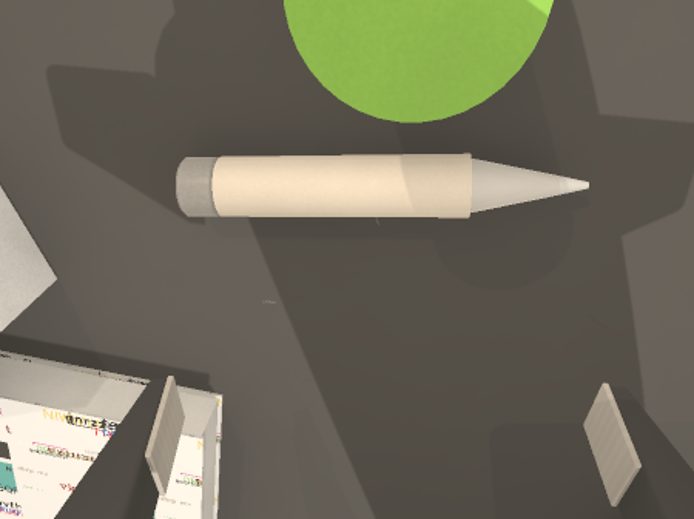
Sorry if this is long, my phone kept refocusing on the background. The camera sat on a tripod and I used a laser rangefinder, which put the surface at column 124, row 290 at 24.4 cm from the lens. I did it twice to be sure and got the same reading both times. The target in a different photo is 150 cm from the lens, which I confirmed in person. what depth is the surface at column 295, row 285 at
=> 23.3 cm.
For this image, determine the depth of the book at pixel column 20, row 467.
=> 26.6 cm.
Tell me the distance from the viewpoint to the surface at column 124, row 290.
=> 24.4 cm.
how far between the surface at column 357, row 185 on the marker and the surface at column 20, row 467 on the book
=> 20.7 cm.
